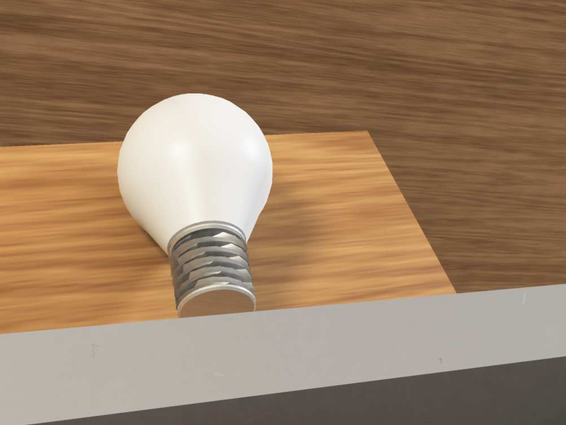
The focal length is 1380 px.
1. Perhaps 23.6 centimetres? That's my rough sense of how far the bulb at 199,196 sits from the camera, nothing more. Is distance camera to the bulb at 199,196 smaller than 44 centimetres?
Yes
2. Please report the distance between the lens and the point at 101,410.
18.4 centimetres
